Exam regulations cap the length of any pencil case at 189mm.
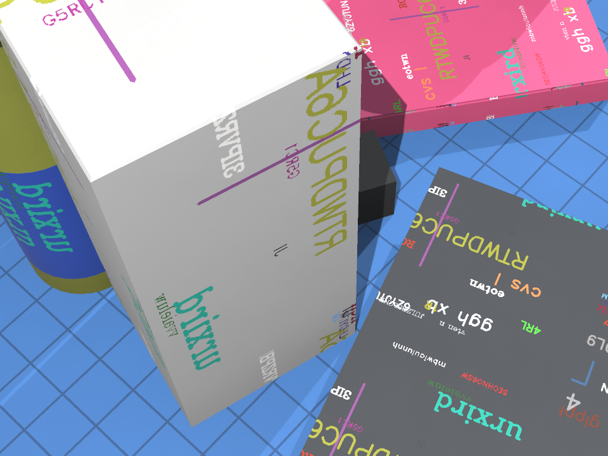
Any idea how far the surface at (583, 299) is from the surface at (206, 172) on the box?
It's about 203mm.
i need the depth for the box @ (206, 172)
Close to 274mm.
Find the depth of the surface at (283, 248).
That's 334mm.
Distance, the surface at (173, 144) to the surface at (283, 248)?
~87mm
